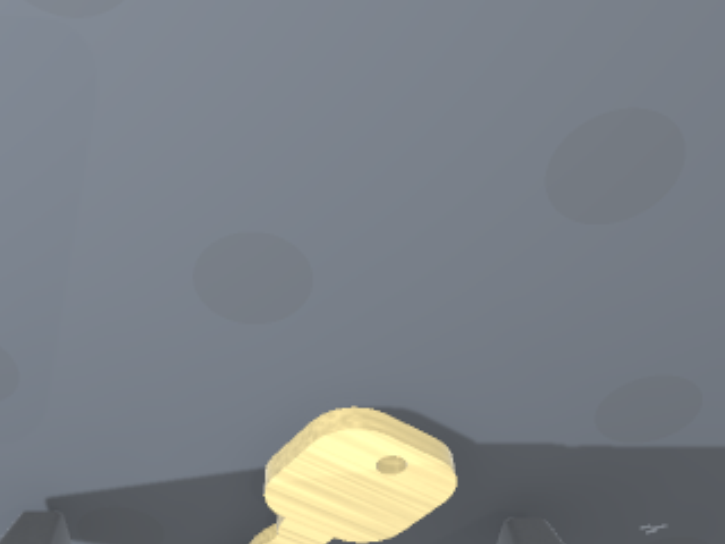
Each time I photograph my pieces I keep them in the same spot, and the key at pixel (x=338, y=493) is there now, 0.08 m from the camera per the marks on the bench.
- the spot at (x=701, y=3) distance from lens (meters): 0.05
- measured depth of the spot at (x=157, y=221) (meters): 0.06
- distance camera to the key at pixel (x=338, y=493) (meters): 0.08
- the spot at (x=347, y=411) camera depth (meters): 0.08
